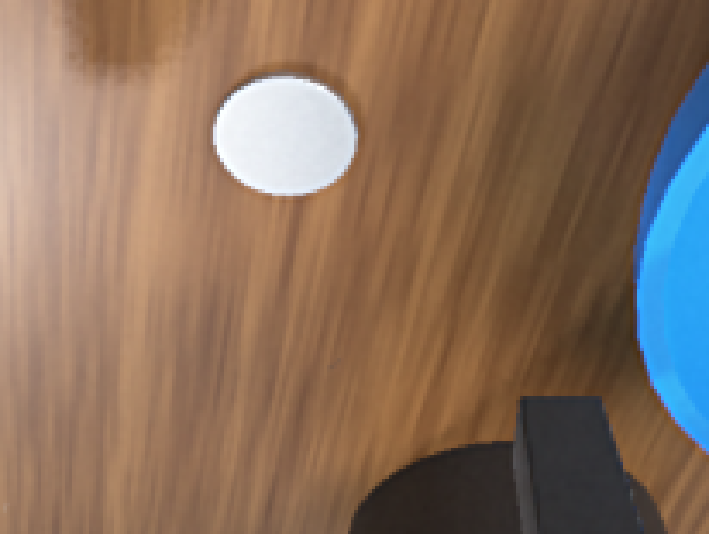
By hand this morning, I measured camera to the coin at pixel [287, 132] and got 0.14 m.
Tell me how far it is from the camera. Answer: The camera is 0.14 m from the coin at pixel [287, 132].
